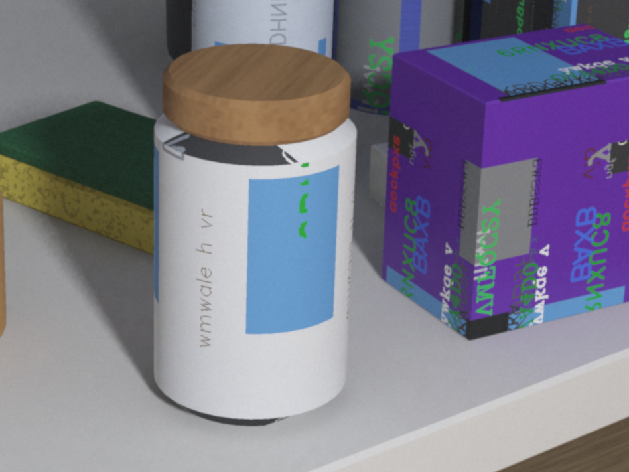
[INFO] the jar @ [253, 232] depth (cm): 65.6
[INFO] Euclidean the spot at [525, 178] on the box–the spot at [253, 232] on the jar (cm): 12.8
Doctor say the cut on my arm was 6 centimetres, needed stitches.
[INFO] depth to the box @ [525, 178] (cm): 74
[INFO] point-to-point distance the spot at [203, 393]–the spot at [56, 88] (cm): 34.6
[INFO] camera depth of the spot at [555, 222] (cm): 75.6
